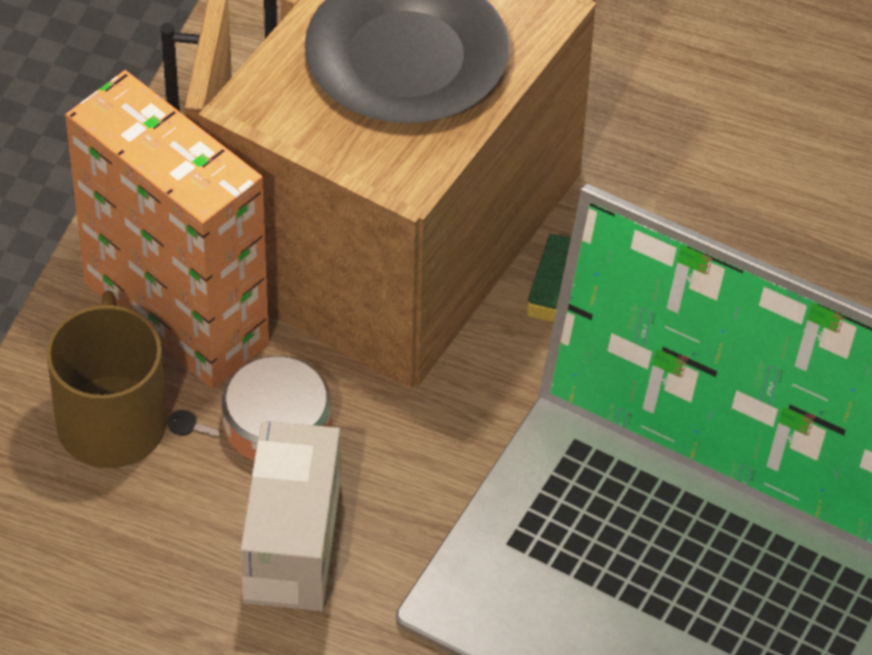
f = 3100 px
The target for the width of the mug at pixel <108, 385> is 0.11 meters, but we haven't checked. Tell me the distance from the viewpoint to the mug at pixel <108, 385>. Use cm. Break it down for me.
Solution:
Real size ~ 8.4 cm
Endpoints: (52, 384), (163, 374)
Size in the image = sqrt((163 - 52)**2 + (384 - 374)**2) = 111 px
Depth = focal length * real size / size in the image = 3100 * 8.4 / 111 = 234.6 cm
